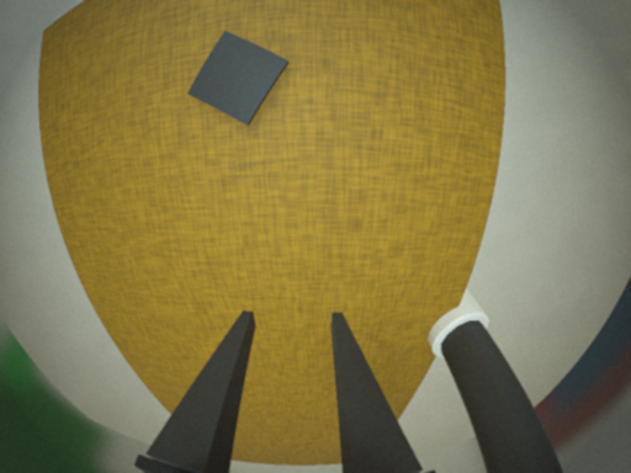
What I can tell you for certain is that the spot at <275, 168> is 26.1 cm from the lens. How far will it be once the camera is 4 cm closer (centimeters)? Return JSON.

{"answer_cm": 22.1}

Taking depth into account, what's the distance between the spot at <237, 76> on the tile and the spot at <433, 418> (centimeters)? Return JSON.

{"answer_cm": 385.7}

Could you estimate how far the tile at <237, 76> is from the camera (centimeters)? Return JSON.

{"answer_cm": 20.8}

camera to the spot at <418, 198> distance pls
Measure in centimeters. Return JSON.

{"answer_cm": 28.1}

